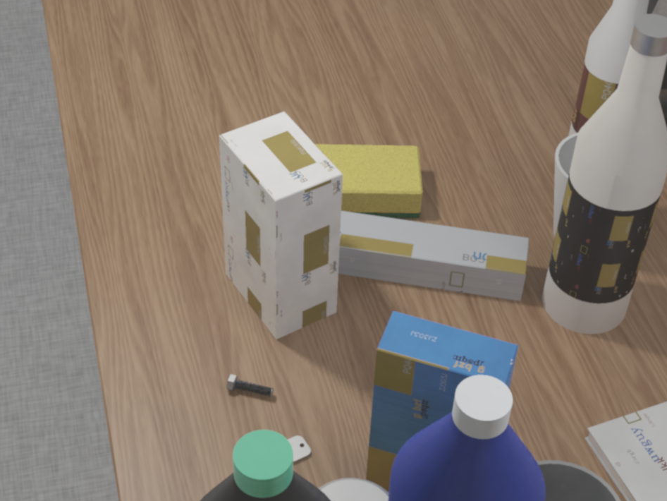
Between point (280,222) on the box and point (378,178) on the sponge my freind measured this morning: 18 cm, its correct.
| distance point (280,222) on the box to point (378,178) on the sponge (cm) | 18 |
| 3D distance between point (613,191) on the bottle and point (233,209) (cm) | 25.9 |
